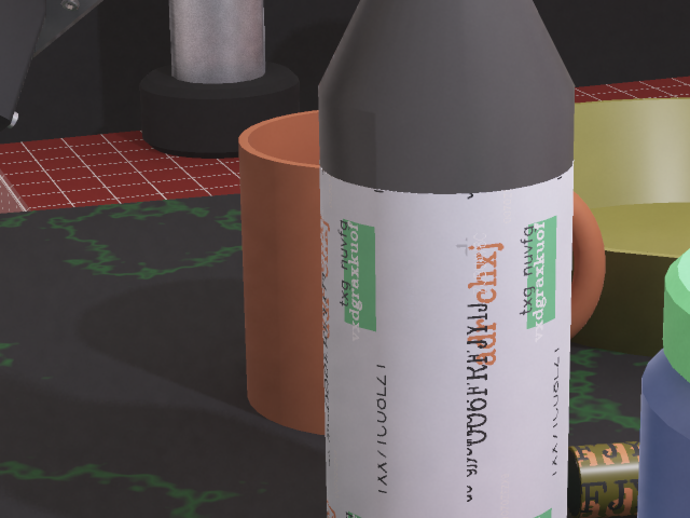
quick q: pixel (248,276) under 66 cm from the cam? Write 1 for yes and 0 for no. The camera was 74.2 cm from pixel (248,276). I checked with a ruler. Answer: 0
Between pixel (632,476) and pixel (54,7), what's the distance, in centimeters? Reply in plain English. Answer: It comes to 25 cm.
